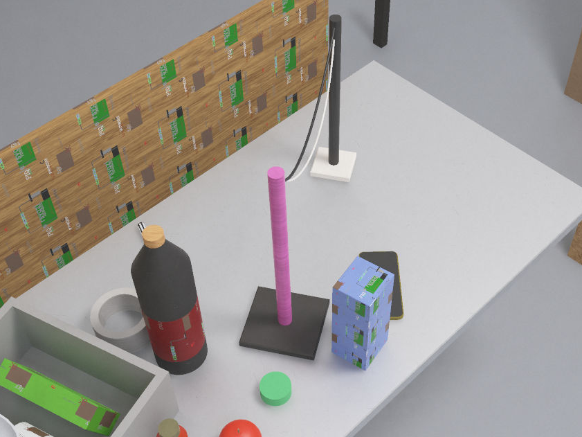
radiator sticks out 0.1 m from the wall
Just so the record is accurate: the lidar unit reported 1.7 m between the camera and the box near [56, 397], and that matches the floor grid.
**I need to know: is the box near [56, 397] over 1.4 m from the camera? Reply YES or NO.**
YES.

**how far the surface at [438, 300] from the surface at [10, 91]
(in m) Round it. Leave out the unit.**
2.6

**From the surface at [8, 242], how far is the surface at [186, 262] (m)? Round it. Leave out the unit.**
0.7

